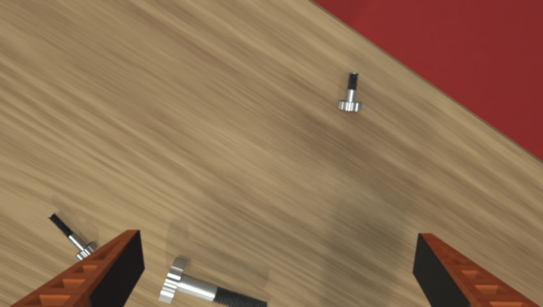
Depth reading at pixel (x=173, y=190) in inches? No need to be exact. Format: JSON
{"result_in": 13}

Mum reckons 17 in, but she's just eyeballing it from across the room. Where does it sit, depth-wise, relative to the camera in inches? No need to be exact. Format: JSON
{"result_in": 13}

